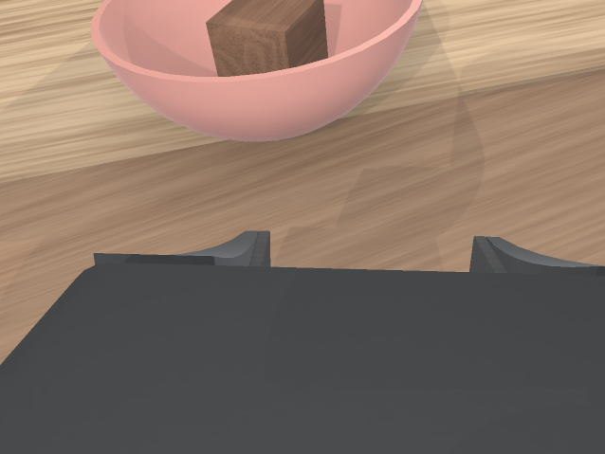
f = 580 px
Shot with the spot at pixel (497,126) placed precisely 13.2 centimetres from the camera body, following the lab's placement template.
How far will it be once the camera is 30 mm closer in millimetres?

102 mm

